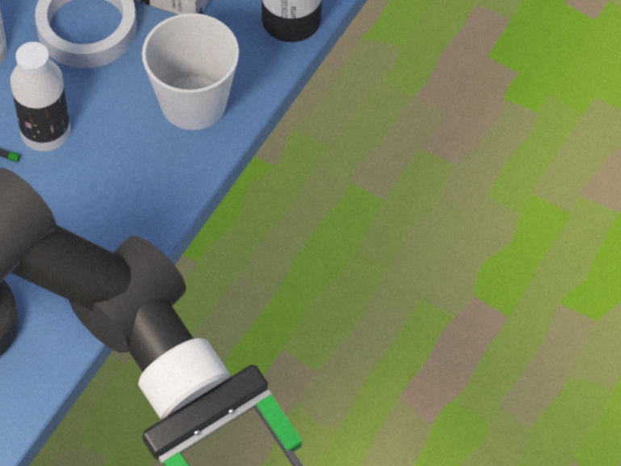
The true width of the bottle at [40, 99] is 0.05 metres.
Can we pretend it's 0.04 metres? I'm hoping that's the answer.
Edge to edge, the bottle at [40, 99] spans 0.05 metres.
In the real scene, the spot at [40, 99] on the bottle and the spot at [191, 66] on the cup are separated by 0.18 metres, point to point.
